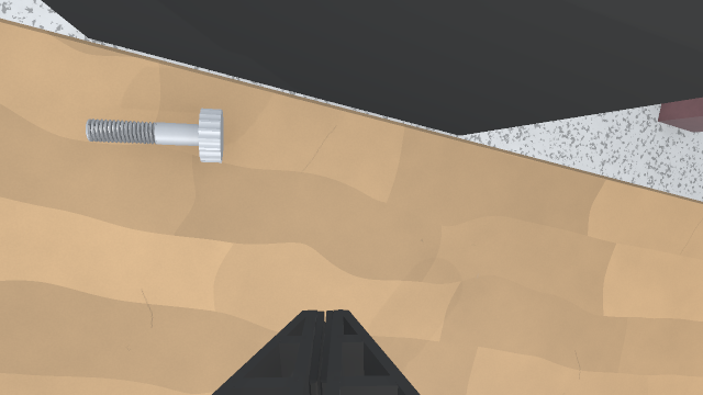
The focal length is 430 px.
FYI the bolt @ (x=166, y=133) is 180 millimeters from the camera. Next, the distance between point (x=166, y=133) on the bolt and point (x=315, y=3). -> It comes to 283 millimeters.
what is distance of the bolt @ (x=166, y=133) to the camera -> 180 millimeters.
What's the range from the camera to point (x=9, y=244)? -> 184 millimeters.
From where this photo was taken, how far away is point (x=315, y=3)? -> 410 millimeters from the camera.
